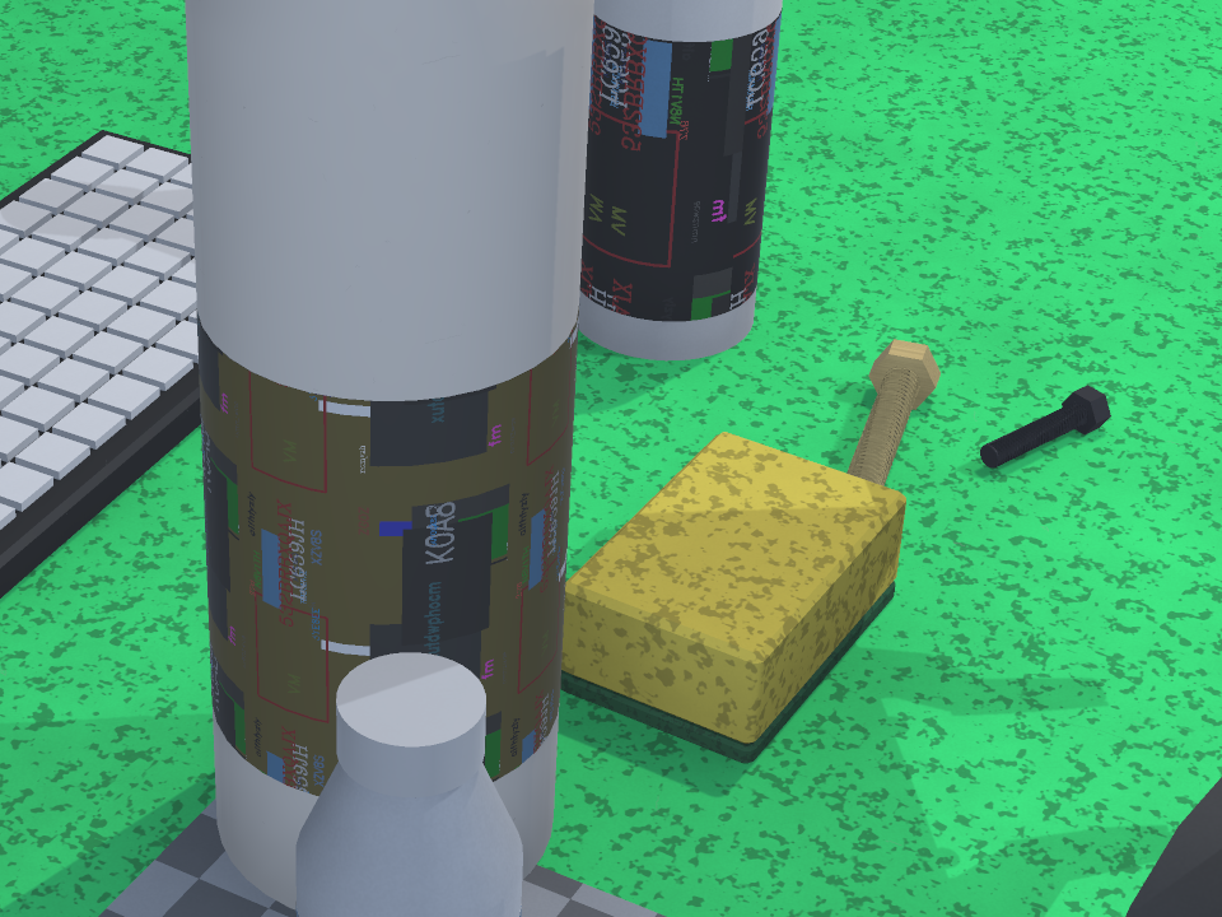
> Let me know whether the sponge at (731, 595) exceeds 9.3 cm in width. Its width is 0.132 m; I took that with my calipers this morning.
yes
